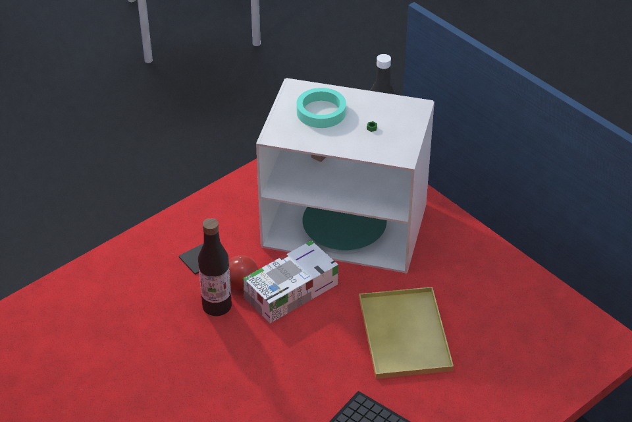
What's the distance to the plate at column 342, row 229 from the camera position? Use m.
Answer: About 2.73 m.
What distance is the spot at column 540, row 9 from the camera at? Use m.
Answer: I'd estimate 4.57 m.
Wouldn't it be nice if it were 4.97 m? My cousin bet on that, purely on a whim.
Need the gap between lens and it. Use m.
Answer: Around 4.57 m.
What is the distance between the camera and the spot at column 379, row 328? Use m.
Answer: 2.54 m from the camera.
